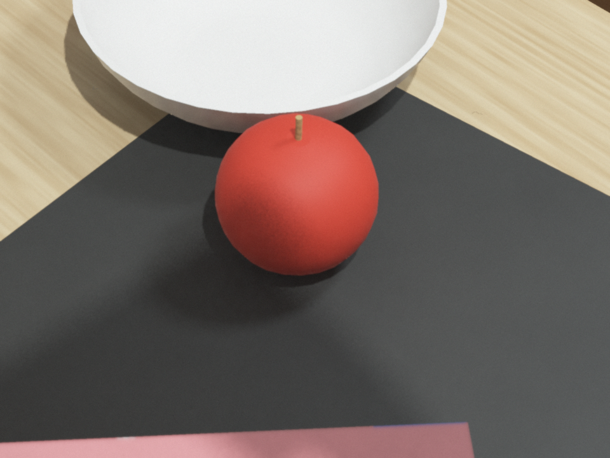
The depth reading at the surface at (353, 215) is 52.2 cm.
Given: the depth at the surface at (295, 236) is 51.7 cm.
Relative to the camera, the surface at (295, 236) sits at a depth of 51.7 cm.
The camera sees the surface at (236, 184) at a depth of 52.2 cm.
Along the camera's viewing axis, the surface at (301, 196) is 51.3 cm out.
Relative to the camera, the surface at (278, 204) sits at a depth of 51.4 cm.
